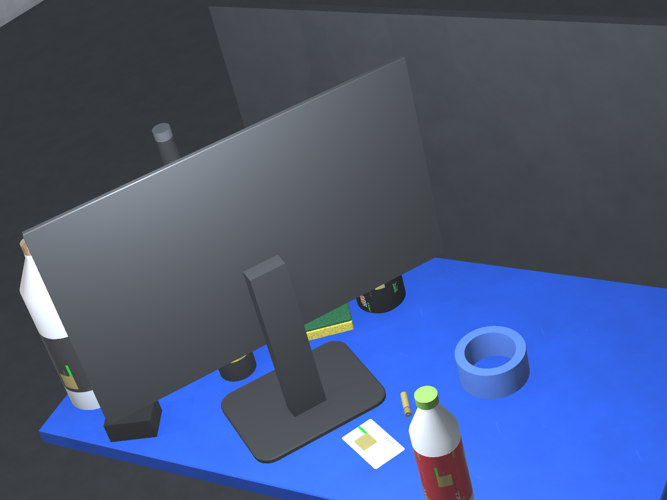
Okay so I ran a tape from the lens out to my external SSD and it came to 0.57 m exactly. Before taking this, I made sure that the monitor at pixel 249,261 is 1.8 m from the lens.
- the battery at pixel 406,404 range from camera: 1.92 m.
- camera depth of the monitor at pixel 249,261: 1.8 m.
